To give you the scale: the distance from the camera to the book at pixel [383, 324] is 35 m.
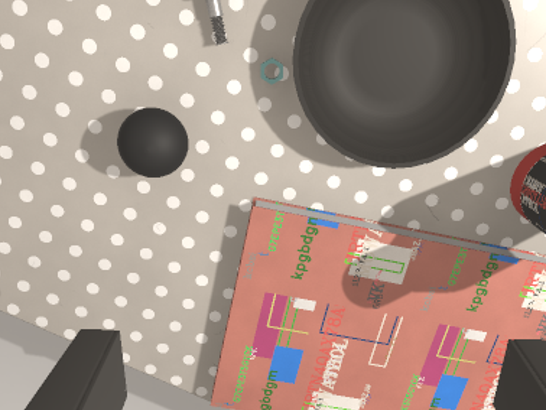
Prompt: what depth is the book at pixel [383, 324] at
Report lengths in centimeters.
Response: It looks closer to 35cm, so I'd double-check that 35 m.

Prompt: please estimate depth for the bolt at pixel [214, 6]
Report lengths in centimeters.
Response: 29.1cm.

